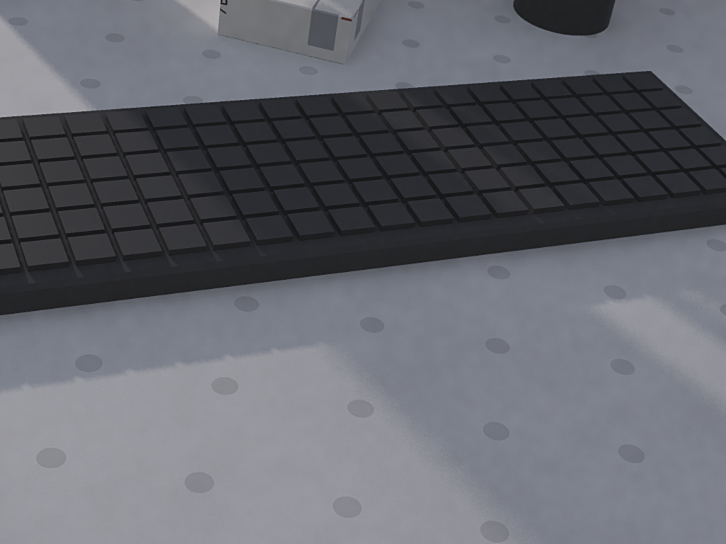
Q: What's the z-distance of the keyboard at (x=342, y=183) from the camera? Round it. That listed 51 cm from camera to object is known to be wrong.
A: 62 cm.
